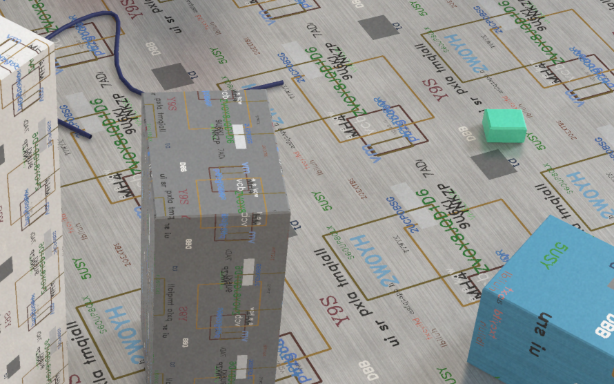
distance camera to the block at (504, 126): 100.6 cm
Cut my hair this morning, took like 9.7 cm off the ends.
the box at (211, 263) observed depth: 72.6 cm
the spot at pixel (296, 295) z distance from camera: 89.8 cm
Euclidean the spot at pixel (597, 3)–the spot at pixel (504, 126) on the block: 18.4 cm
